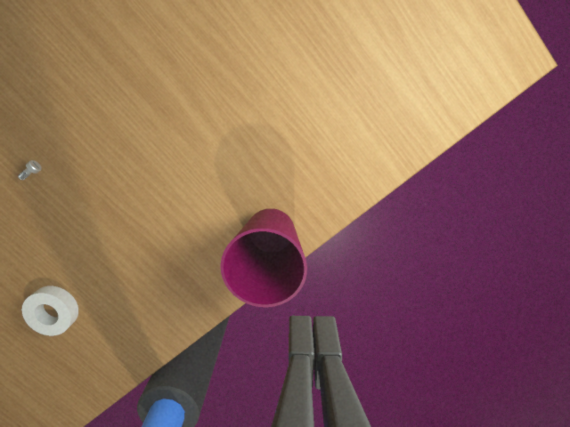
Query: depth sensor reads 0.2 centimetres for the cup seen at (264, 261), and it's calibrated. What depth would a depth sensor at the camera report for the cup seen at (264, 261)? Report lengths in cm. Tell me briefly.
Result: I think there's been a mix-up: it looks like 46.5 centimetres, not 0.2 centimetres.
